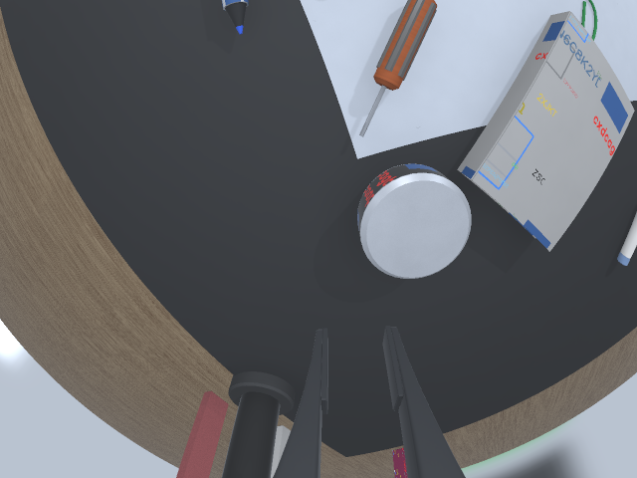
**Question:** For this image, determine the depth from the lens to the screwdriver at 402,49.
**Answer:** It's about 15 centimeters away.

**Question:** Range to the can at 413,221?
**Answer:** Somewhere near 19 centimeters.

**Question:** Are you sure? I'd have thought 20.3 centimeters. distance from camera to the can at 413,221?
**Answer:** It's 19 centimeters away.

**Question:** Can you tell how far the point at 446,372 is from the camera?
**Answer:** Roughly 32.4 centimeters.

